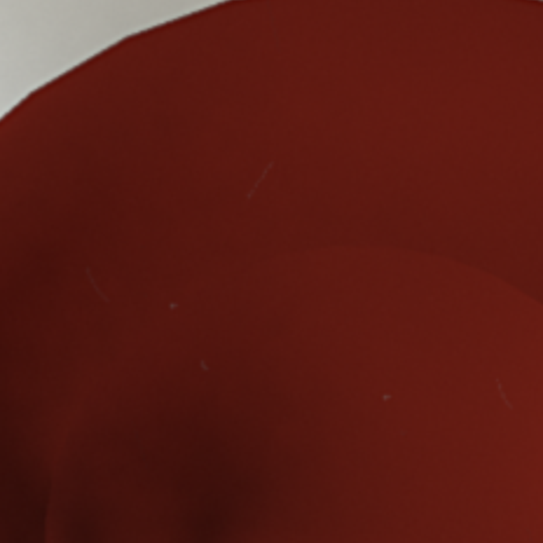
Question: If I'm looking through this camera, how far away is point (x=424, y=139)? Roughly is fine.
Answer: Roughly 0.16 metres from the viewpoint.

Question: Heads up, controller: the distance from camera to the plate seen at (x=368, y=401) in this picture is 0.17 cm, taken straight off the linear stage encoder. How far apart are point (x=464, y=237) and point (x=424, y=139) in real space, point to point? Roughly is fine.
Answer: Just about 0.02 metres.

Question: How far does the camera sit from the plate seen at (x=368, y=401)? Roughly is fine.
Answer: It looks closer to 0.17 metres, so I'd double-check that 0.17 cm.

